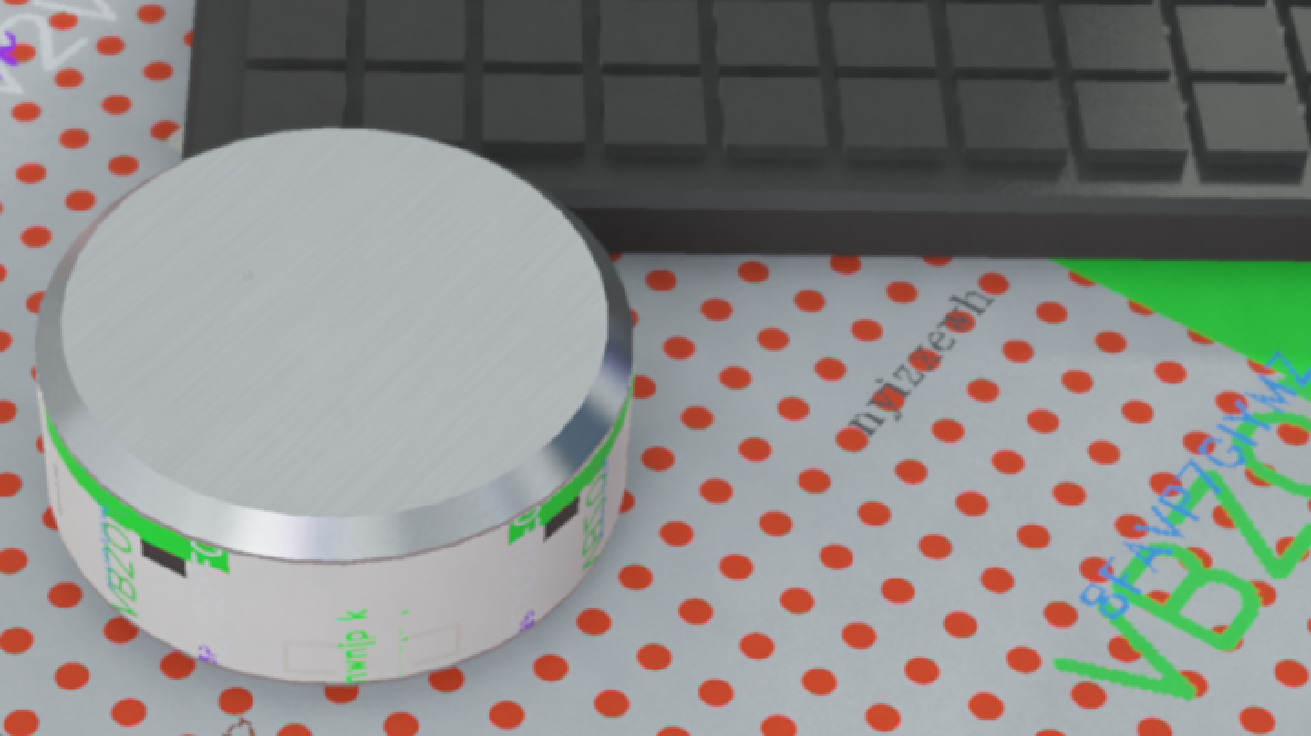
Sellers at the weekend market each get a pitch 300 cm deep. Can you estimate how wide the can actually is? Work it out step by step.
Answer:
Distance ≈ 46.4 cm
Edges: (41, 408), (629, 408)
Span in the image = 629 - 41 = 588 px
Focal length ≈ 3350 px
True span = distance × span in the image / focal length = 46.4 × 588 / 3350 = 8.1 cm
